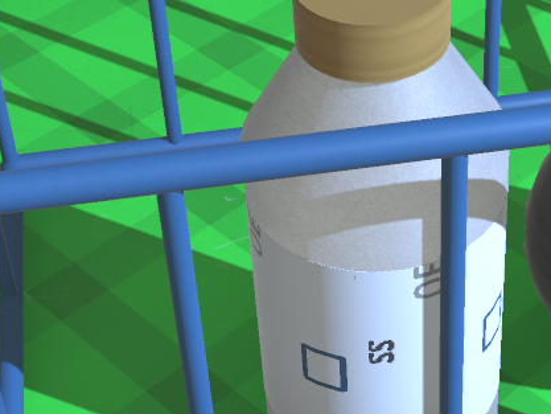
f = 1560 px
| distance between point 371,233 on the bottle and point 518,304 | 4.3 inches |
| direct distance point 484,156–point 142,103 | 7.3 inches |
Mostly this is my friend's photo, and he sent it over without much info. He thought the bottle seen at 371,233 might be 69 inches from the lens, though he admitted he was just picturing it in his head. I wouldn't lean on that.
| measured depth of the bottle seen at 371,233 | 11.7 inches |
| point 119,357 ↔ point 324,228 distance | 4.3 inches |
